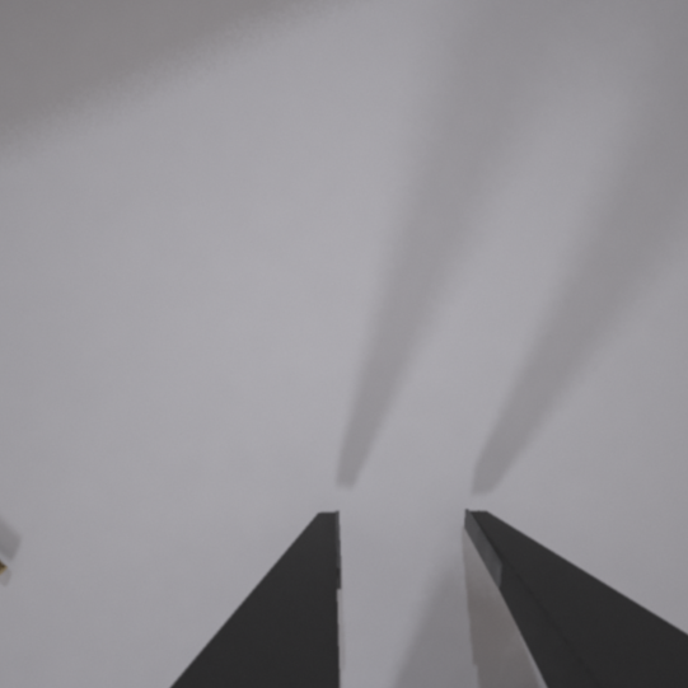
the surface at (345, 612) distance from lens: 11.2 centimetres
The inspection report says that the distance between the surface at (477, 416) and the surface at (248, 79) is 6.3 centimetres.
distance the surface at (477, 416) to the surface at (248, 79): 6.3 centimetres
